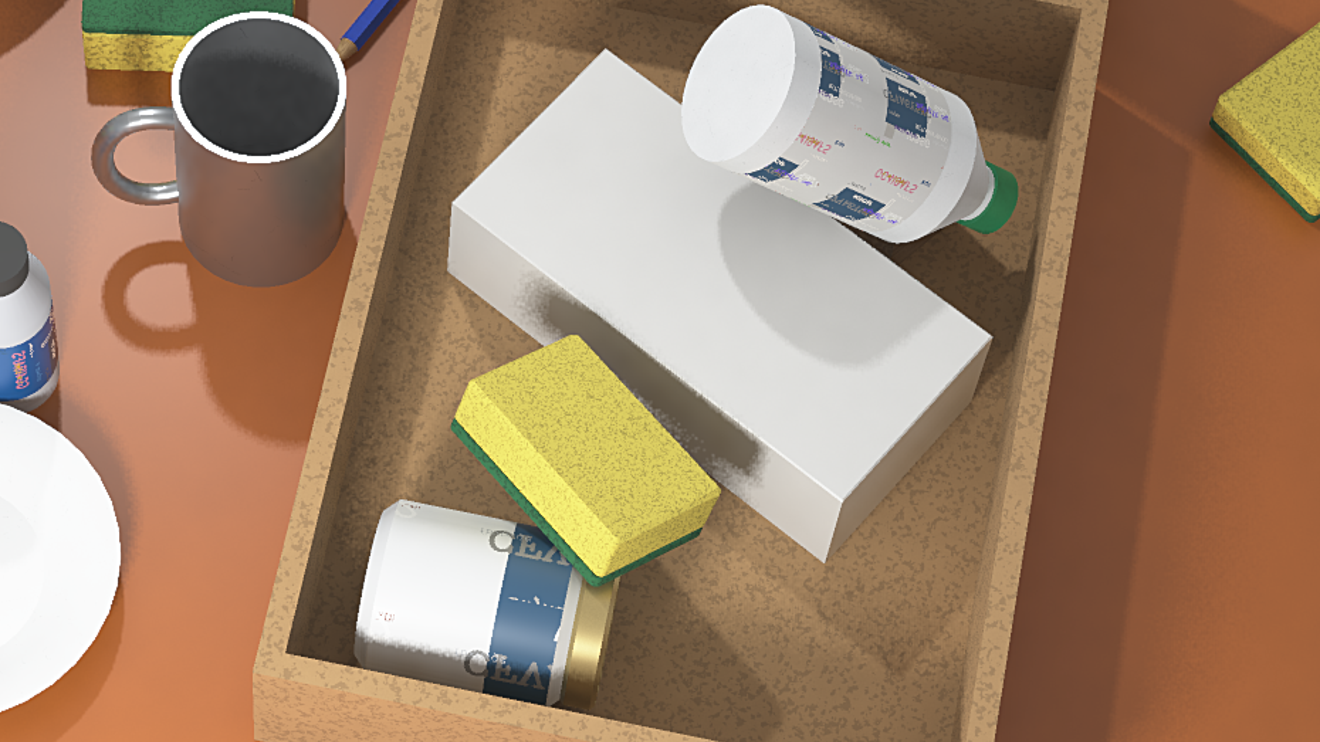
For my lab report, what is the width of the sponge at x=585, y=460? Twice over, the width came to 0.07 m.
0.07 m
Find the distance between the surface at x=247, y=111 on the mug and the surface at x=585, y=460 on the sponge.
0.26 m
